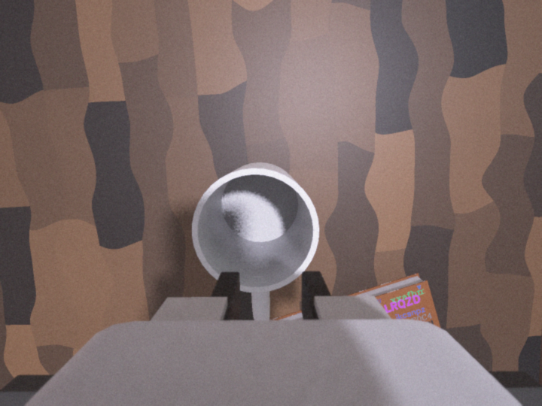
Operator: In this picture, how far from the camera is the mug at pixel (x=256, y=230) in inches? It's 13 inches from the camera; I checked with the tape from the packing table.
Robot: 13 inches
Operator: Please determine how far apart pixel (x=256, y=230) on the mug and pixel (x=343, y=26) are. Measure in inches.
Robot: 7.9 inches
